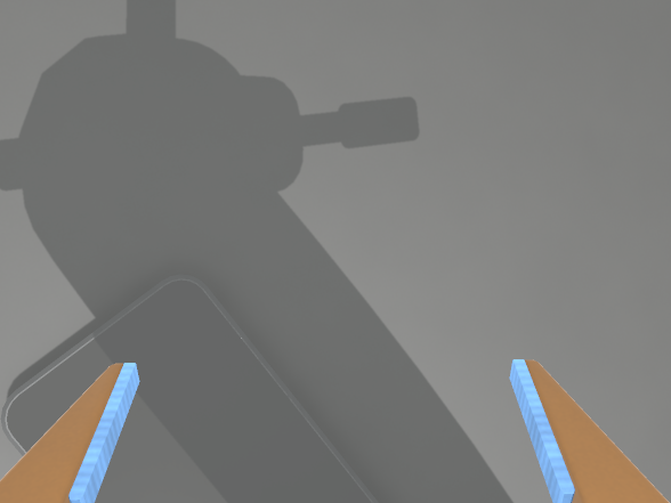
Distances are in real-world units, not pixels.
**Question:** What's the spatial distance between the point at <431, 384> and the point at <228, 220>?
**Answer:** roughly 9.6 cm

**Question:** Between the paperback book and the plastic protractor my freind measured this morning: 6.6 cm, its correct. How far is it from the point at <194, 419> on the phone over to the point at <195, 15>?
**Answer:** roughly 14 cm

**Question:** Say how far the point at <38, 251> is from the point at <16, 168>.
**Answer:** roughly 2.8 cm

